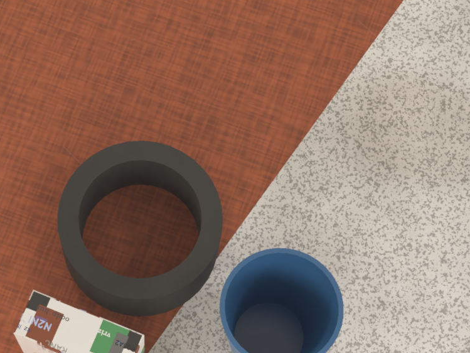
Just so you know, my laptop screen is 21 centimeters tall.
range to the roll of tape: 79.8 centimeters
